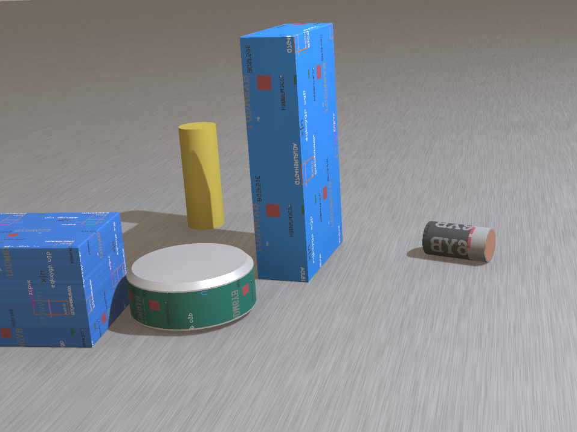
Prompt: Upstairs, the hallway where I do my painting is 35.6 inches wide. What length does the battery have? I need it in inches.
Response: 2.1 inches

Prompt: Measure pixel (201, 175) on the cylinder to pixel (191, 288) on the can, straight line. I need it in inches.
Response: 8.7 inches

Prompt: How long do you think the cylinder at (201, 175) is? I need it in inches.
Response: 3.7 inches

